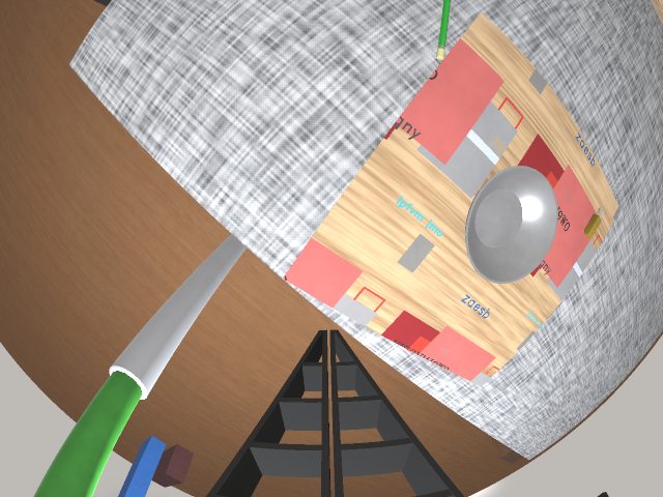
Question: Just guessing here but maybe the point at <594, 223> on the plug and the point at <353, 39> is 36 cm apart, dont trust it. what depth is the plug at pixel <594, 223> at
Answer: 29.4 cm.

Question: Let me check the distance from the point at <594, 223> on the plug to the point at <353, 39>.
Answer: Roughly 42.5 cm in a straight line.

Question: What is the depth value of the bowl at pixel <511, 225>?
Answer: 30.3 cm, roughly.

